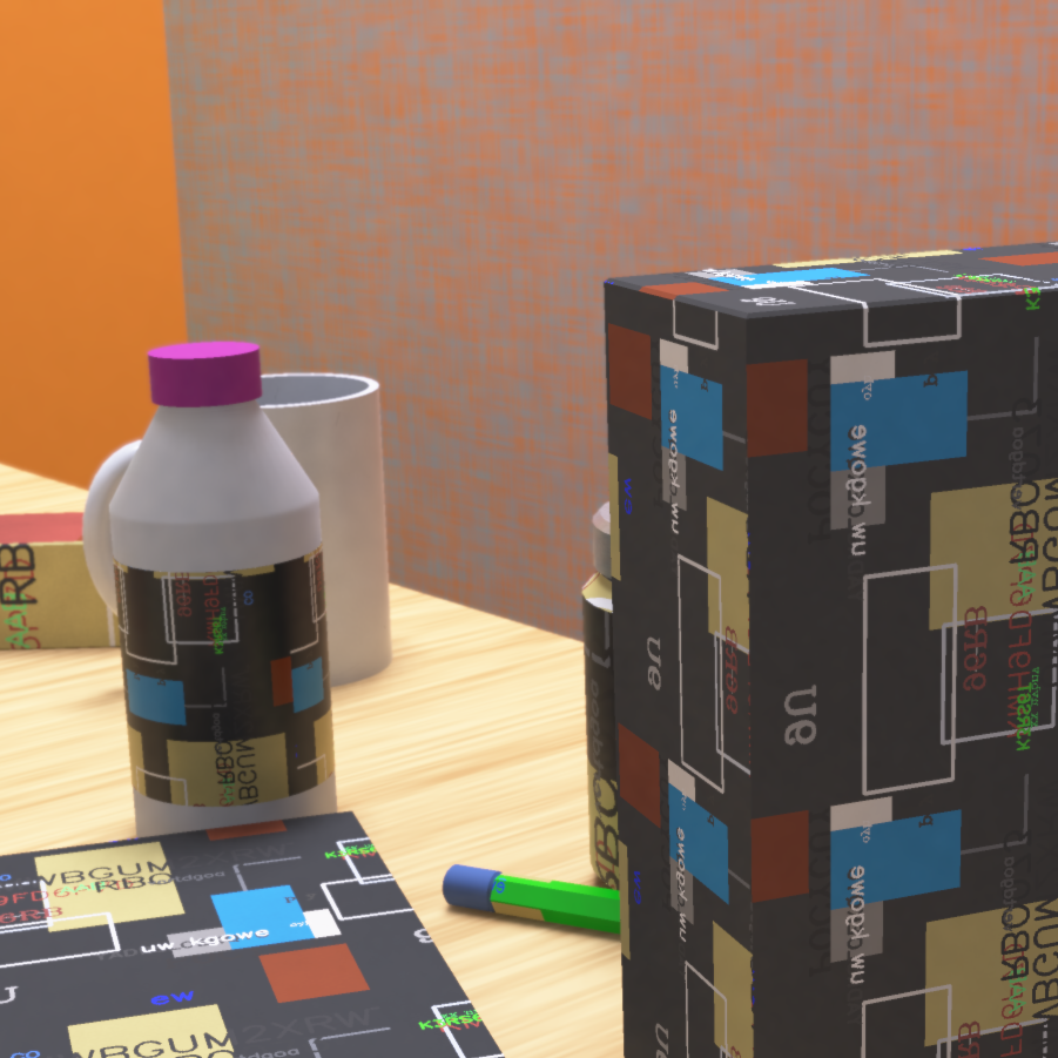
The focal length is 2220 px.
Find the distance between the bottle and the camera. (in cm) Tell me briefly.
Around 58.8 centimeters.
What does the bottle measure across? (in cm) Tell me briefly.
The bottle: about 5.6 centimeters.
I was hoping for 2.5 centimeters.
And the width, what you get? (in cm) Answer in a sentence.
I'd say 5.6 centimeters.
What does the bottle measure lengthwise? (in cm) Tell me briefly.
About 13 centimeters.
